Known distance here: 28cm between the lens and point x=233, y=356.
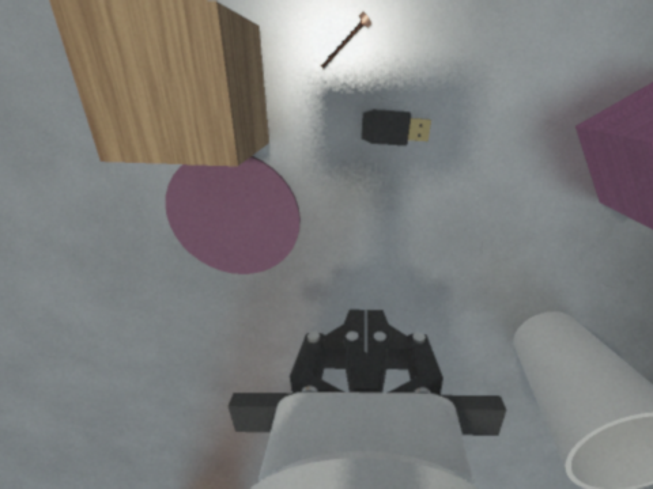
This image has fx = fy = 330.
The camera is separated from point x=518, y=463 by 32.3cm.
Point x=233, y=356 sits 28cm from the camera.
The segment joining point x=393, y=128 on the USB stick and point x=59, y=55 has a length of 18.2cm.
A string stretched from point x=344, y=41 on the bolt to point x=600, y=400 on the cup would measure 23.5cm.
